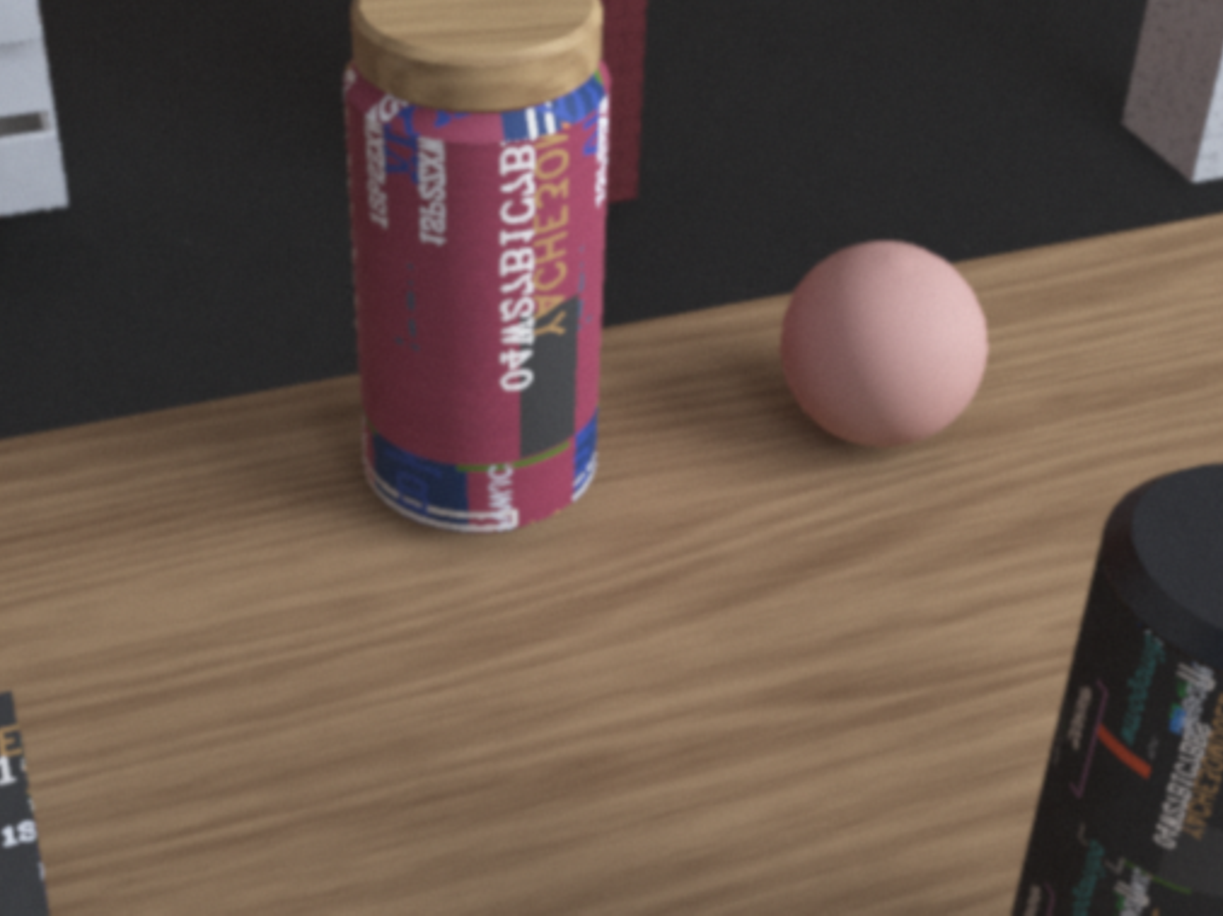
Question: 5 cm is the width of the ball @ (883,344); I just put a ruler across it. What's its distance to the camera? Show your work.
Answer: Real size ≈ 5.0 cm (given)
Edges: (781, 344), (984, 344)
Size in pixels = 984 - 781 = 203 px
Focal length ≈ 1900 px
Depth = focal length * real size / size in pixels = 1900 * 5.0 / 203 = 46.8 cm
